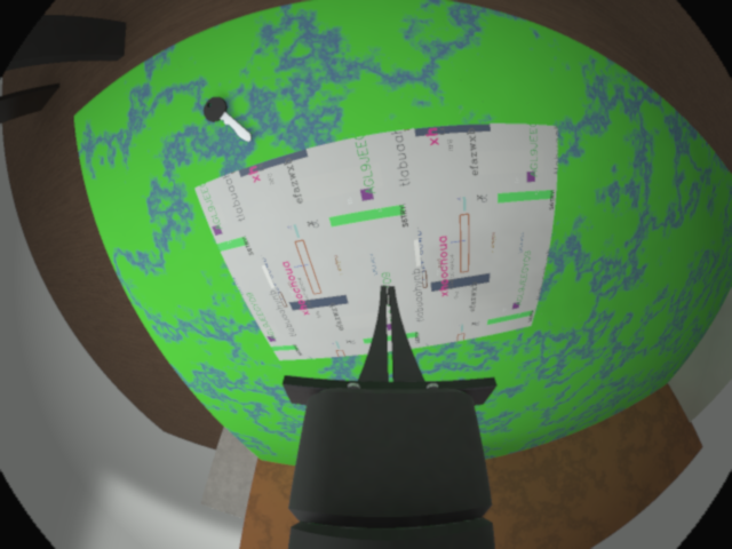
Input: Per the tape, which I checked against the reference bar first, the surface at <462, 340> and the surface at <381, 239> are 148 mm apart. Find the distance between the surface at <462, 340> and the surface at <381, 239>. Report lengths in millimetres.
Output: 148 mm
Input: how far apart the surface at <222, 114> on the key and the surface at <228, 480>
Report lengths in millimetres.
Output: 2082 mm
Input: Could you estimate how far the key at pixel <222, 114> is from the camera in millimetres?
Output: 141 mm
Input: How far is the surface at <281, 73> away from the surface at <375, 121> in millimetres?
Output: 74 mm
